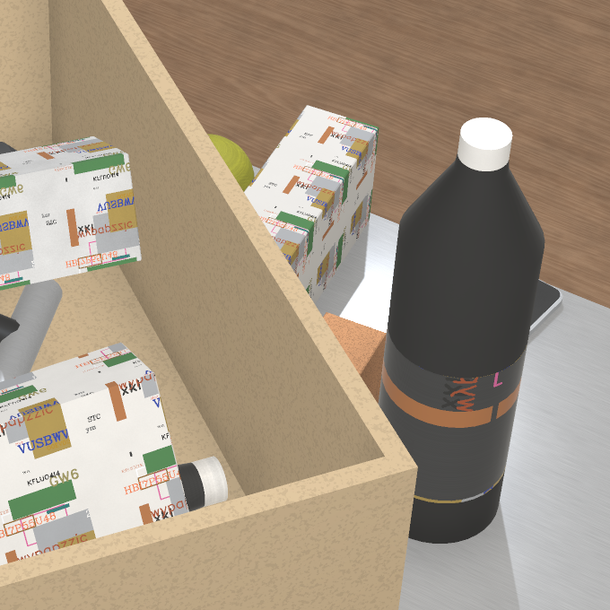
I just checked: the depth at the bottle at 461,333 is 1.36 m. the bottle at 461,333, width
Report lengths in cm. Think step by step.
Distance = 136.0 cm, as given
Edges: (388, 321), (527, 339)
Size in the image = sqrt((527 - 388)^2 + (339 - 321)^2) = 140 px
Focal length: about 2210 px
Actual size = distance * size in the image / focal length = 136.0 * 140 / 2210 = 8.6 cm
